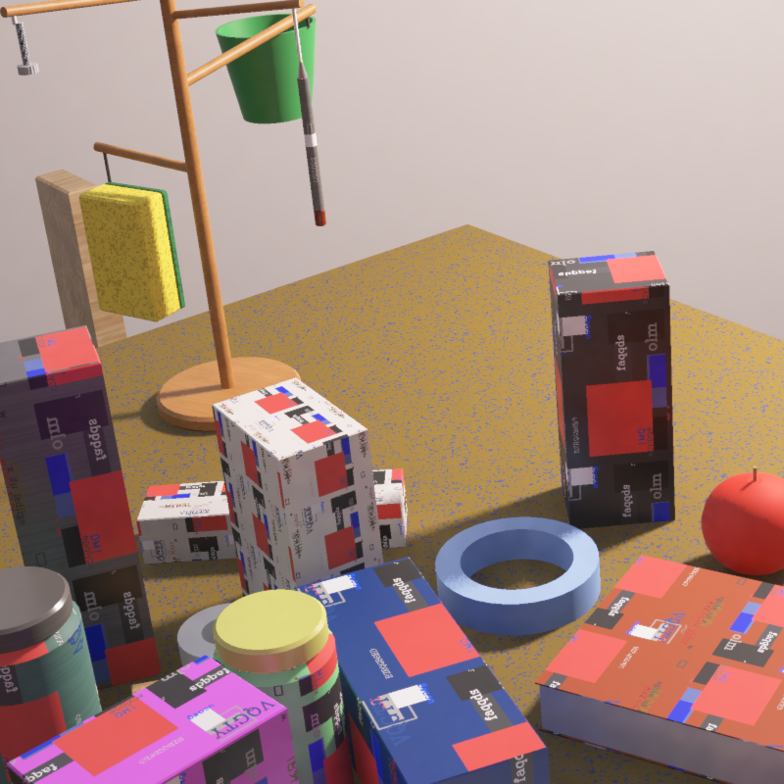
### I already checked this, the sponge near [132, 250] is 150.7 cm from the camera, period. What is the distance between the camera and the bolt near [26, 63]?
About 128.1 cm

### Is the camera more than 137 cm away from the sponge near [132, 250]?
Yes

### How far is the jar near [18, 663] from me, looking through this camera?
About 98.7 cm

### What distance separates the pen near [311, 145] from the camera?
About 138.5 cm

